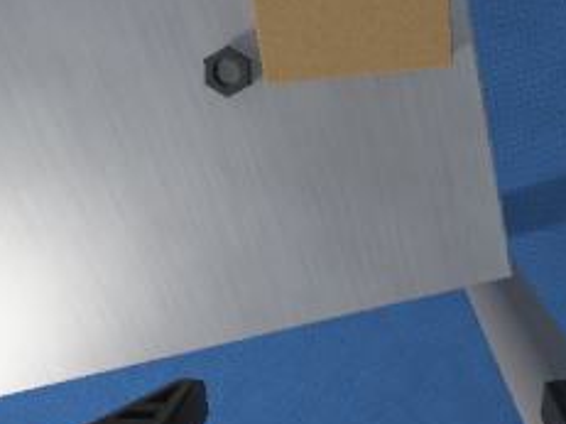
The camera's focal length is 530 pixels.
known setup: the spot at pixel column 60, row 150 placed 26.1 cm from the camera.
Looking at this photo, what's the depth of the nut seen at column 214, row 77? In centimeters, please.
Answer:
About 23.3 cm.
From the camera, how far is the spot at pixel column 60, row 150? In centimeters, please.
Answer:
26.1 cm.
